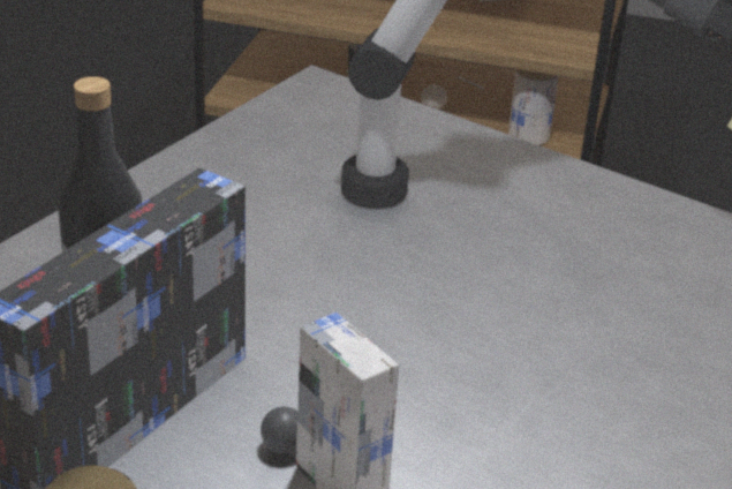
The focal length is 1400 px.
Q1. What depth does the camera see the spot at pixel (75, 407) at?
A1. Depth: 1161 mm.

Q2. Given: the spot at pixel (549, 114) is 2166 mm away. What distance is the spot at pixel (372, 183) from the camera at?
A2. 1570 mm.

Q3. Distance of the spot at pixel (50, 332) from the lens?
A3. 1075 mm from the camera.

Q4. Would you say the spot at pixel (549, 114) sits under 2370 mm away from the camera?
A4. Yes.

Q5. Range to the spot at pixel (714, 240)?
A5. 1567 mm.

